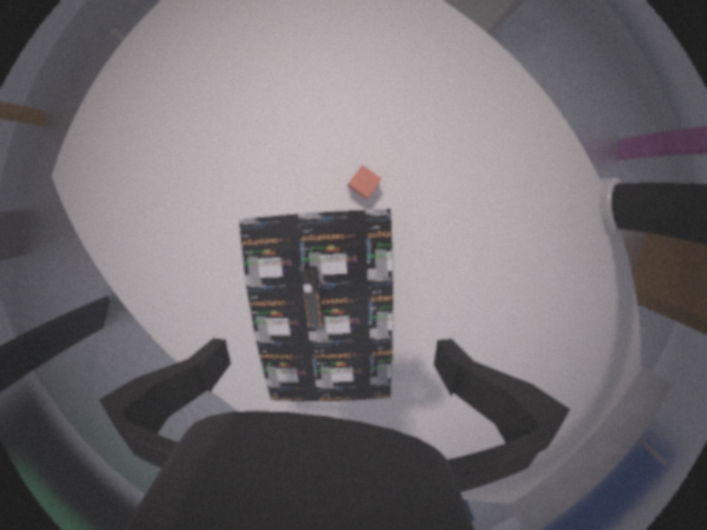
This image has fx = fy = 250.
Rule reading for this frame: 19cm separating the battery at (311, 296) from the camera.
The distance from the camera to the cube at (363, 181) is 20cm.
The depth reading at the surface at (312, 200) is 22cm.
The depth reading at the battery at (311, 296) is 19cm.
